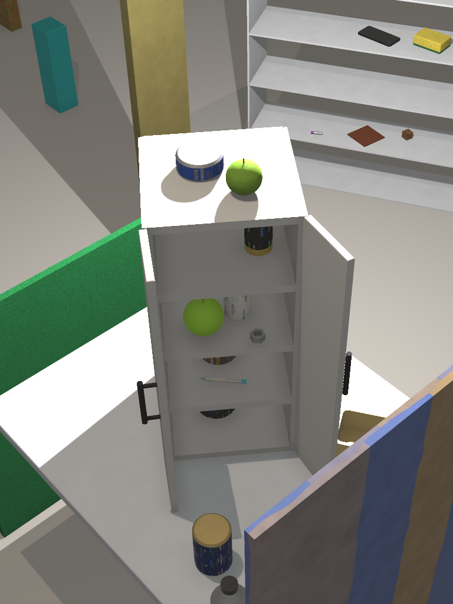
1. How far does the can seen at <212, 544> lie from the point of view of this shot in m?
I'd estimate 1.75 m.
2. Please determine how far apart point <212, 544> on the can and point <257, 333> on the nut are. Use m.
That's roughly 0.4 m.
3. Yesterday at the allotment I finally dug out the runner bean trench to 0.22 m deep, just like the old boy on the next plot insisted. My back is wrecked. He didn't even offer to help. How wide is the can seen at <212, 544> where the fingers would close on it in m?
Approximately 0.07 m.
